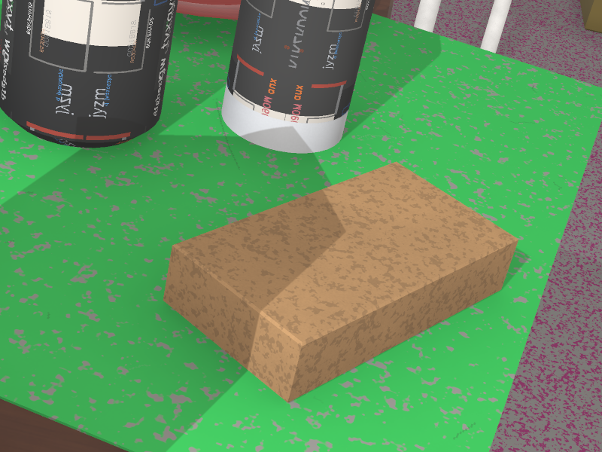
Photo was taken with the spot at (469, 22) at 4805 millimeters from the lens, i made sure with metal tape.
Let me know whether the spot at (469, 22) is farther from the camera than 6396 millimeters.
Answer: no
